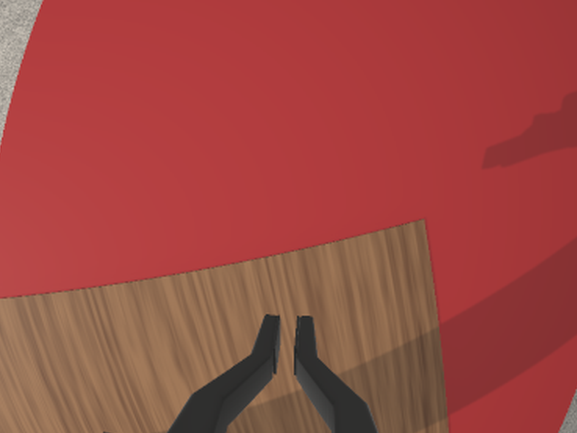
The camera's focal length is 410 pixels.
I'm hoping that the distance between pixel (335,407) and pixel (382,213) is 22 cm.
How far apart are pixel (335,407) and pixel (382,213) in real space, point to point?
18 cm
